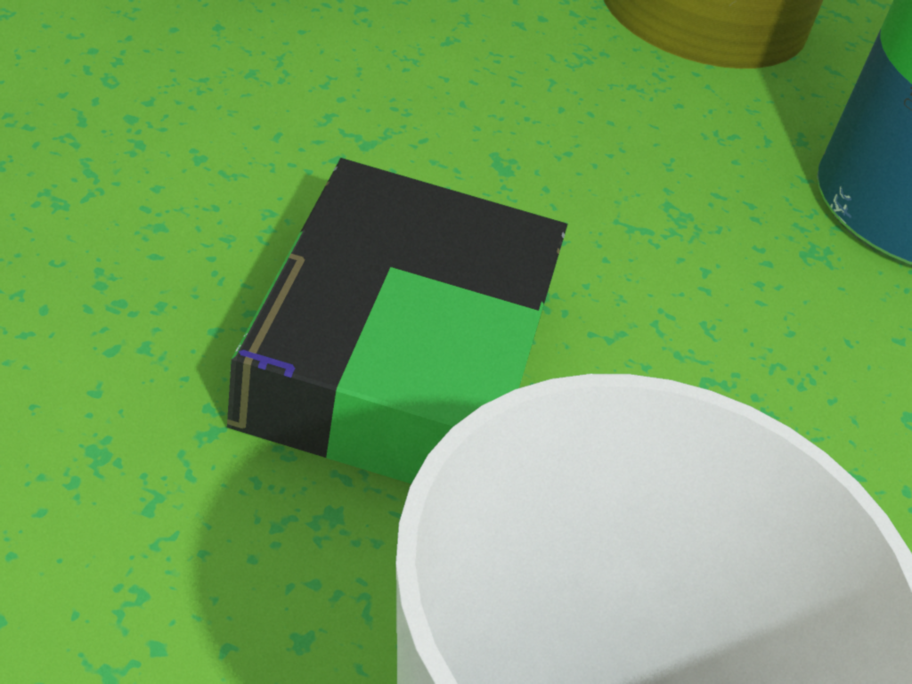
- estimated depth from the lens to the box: 34 centimetres
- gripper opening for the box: 7 centimetres
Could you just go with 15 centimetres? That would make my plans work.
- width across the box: 7 centimetres
